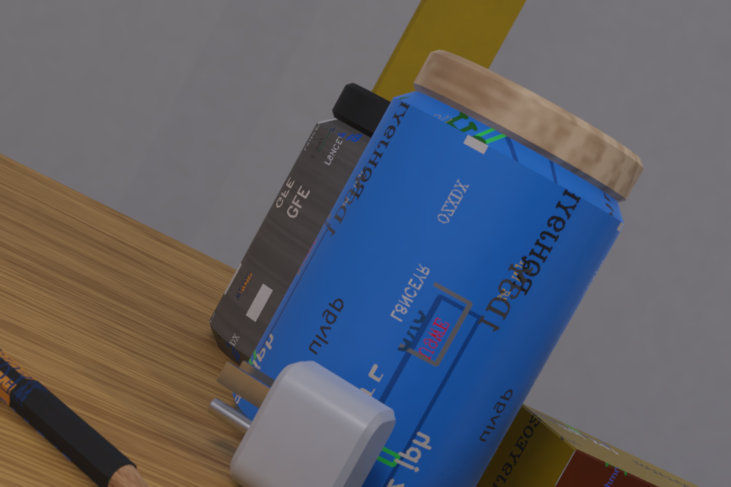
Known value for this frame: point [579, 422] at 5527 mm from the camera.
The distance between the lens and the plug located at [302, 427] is 391 mm.
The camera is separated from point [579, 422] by 5527 mm.
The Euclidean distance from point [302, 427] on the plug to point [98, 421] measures 58 mm.
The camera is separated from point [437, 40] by 2996 mm.
